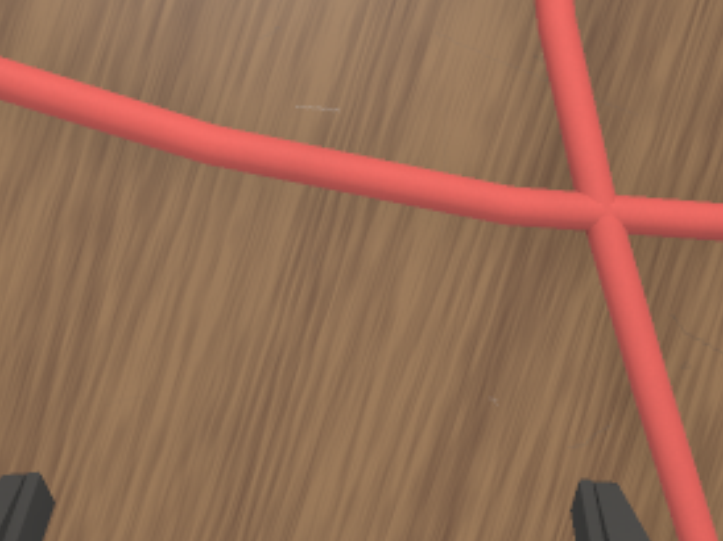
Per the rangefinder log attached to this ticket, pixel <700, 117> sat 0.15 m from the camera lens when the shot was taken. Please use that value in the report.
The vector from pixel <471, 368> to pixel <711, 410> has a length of 0.043 m.
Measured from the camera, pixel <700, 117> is 0.15 m away.
